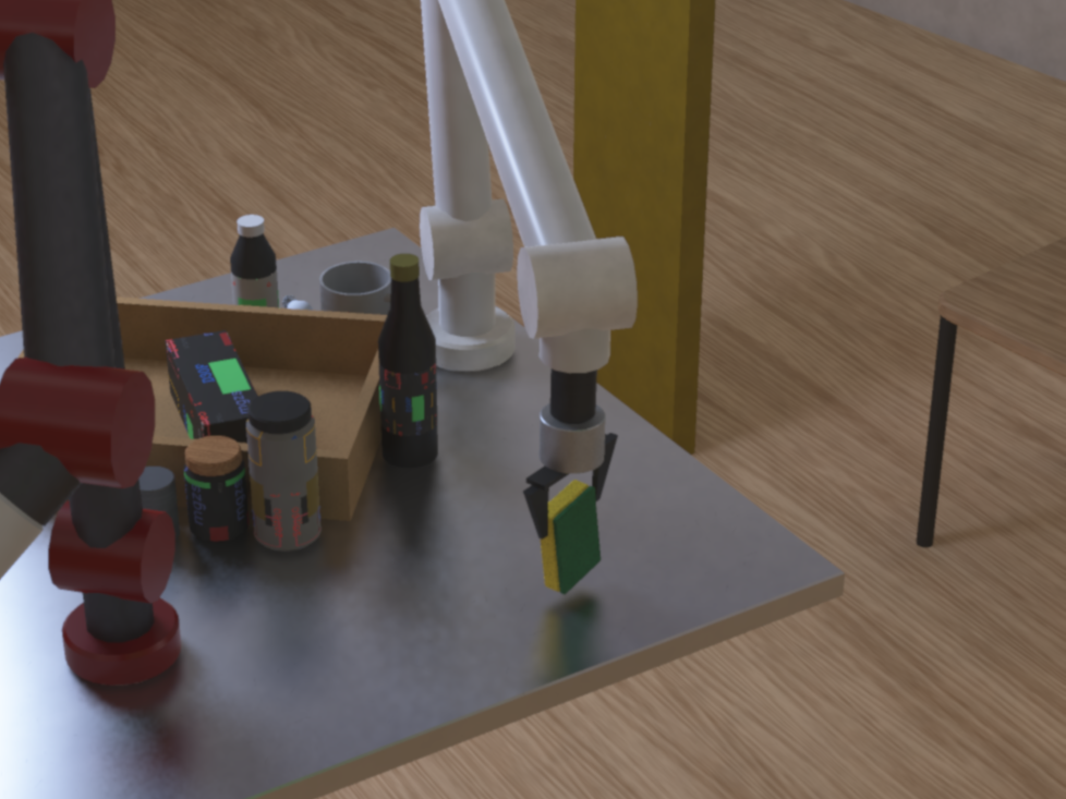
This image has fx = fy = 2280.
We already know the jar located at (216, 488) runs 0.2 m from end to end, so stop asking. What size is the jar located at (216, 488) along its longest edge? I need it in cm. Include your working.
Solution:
Actual size: about 20.0 cm (as stated)
Answer: 20.0 cm
